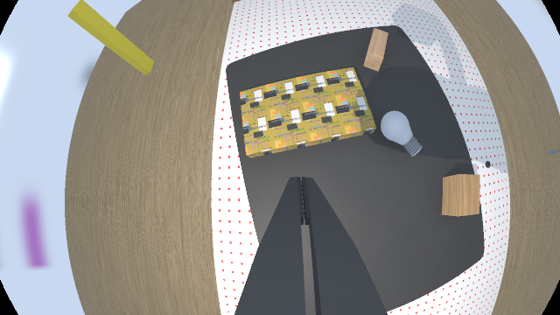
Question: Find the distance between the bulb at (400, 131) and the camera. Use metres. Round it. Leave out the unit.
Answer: 0.25

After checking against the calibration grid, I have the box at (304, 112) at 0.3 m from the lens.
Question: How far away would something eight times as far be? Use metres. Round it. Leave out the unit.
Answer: 2.4

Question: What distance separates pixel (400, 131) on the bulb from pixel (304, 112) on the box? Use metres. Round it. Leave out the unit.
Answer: 0.16

